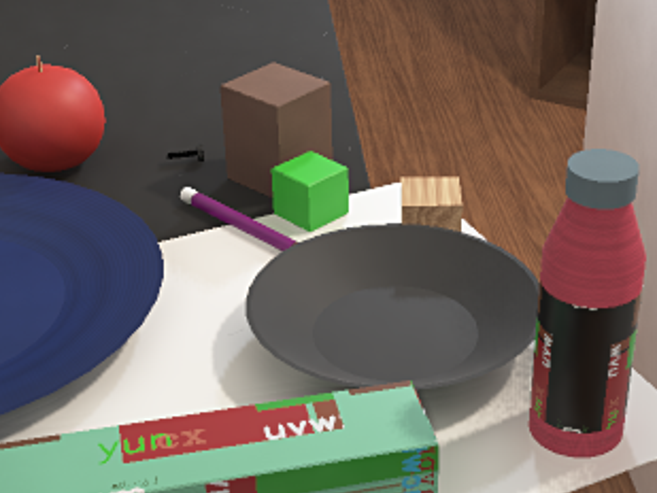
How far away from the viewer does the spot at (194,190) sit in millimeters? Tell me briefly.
Looks like 817 mm.
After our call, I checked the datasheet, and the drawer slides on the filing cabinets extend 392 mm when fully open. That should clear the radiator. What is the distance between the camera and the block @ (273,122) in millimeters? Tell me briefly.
Approximately 774 mm.
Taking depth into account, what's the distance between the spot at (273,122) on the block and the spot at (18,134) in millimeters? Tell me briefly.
Just about 165 mm.
